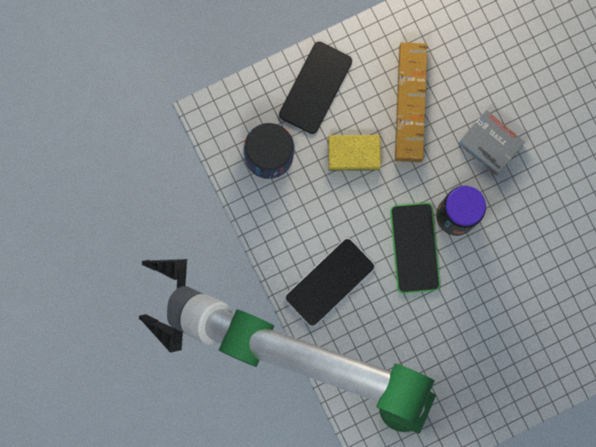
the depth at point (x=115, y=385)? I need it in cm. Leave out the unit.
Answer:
390
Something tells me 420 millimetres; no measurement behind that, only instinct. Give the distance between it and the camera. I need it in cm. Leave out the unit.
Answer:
390
